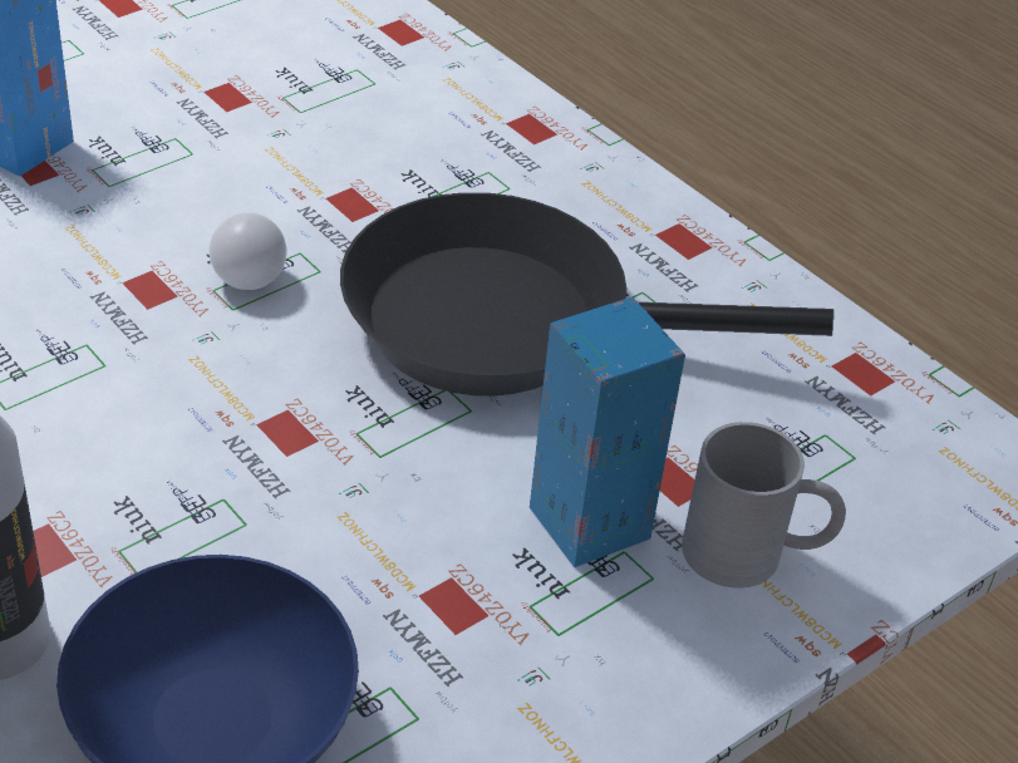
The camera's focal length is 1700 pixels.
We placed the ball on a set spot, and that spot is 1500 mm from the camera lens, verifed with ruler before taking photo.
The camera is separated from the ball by 1500 mm.
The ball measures 67 mm across.
